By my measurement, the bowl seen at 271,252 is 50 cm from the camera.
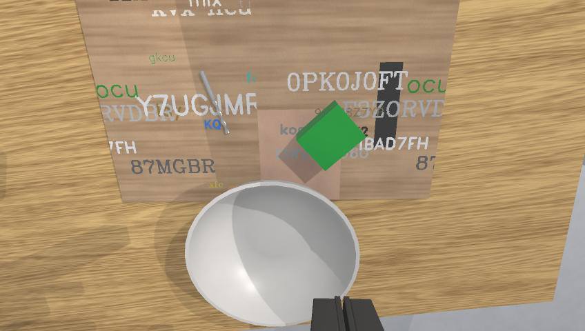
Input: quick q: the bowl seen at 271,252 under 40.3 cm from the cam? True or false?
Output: false
